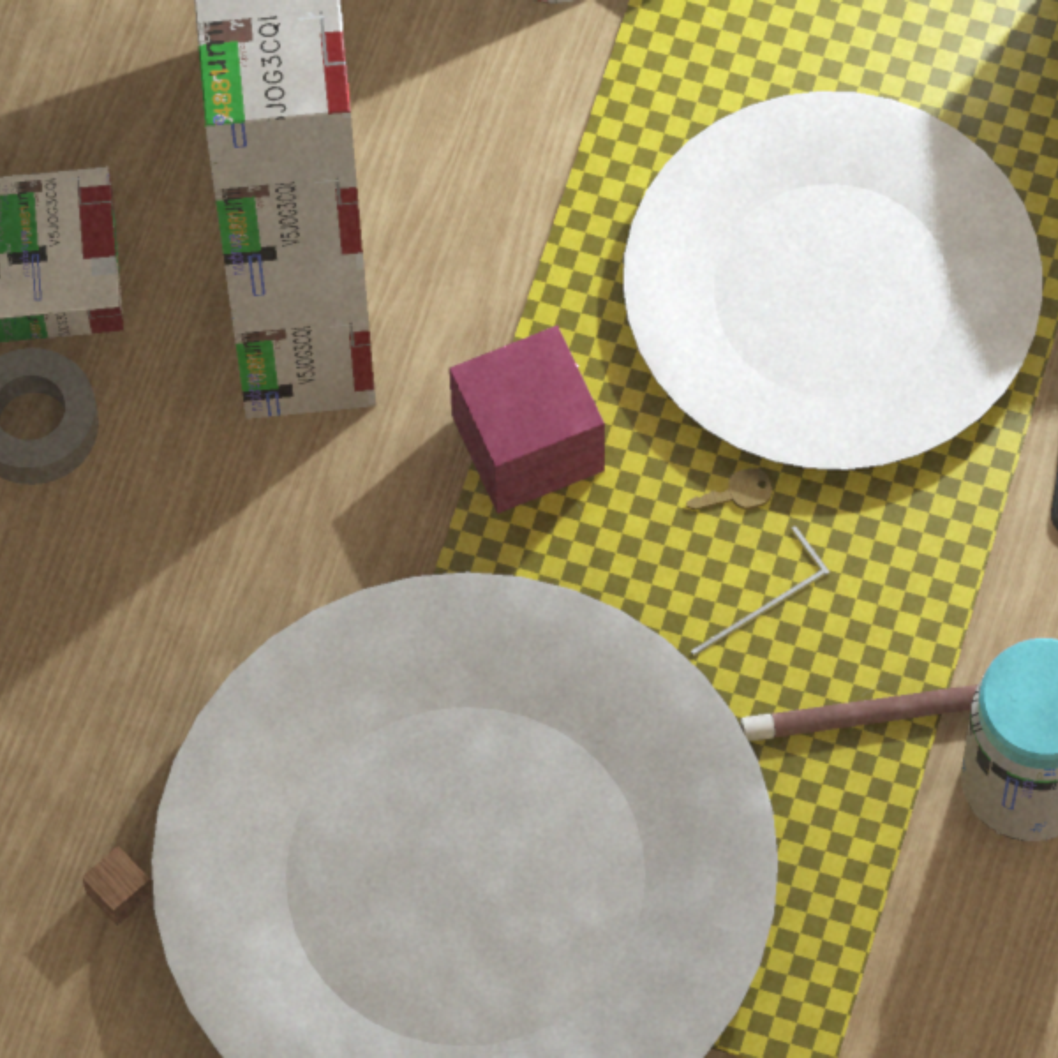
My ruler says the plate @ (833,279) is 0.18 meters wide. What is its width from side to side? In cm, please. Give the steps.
Real size = 18.0 cm (given)
There's nothing to calculate: the width is 18.0 cm.
